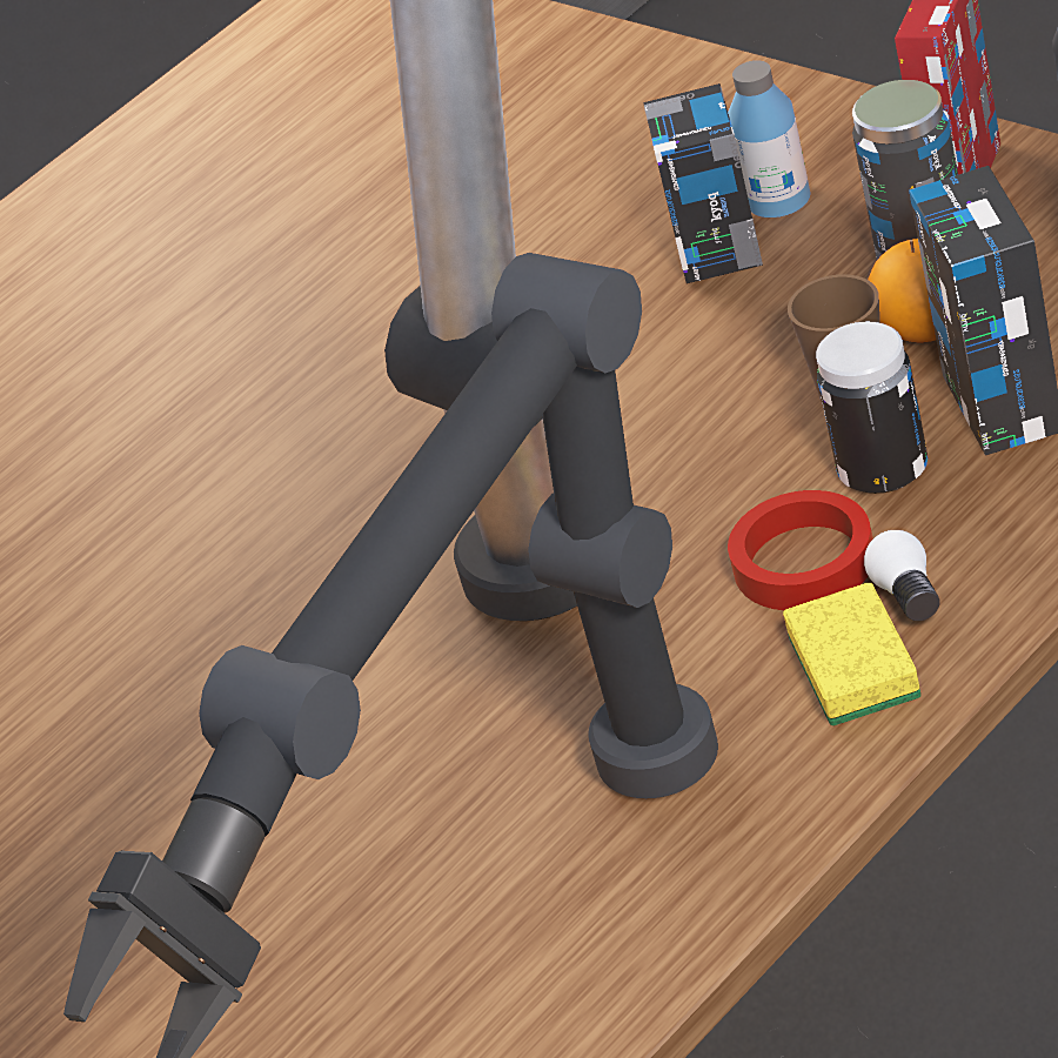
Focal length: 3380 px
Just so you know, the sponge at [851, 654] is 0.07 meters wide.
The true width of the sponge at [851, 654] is 0.07 meters.
